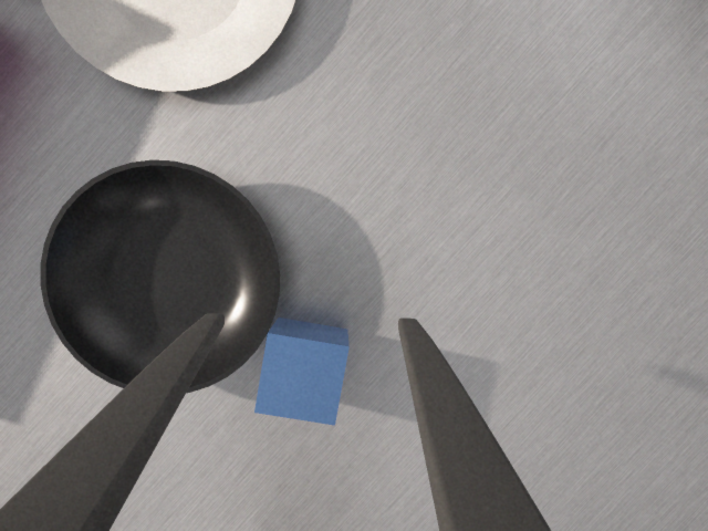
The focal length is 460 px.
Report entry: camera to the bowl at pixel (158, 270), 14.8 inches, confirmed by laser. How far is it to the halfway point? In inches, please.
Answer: That comes to 7.4 inches.
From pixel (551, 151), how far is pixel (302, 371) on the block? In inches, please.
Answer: 10.7 inches
